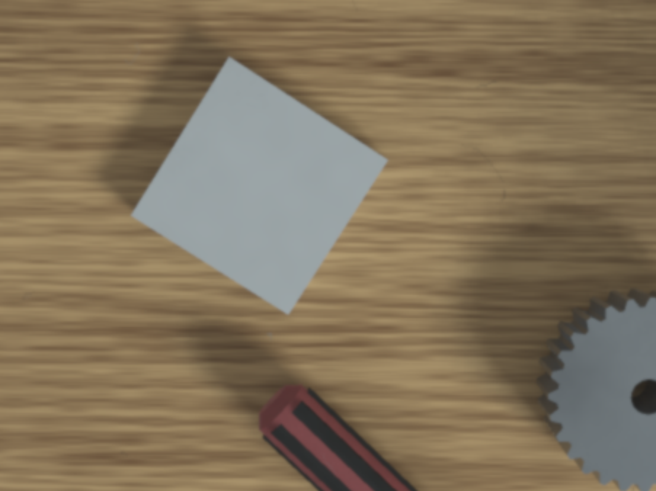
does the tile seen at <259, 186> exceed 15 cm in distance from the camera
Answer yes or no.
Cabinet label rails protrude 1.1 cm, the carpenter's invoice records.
yes

